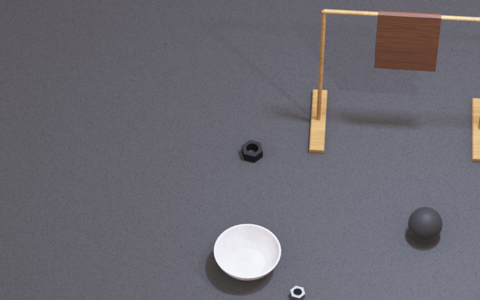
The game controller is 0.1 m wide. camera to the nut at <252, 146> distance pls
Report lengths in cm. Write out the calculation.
Actual size ≈ 4.2 cm
Opposite edges: (241, 151), (262, 151)
Size in the image = 262 - 241 = 21 px
Focal length ≈ 2100 px
Distance from the camera = focal length * actual size / size in the image = 2100 * 4.2 / 21 = 420.0 cm
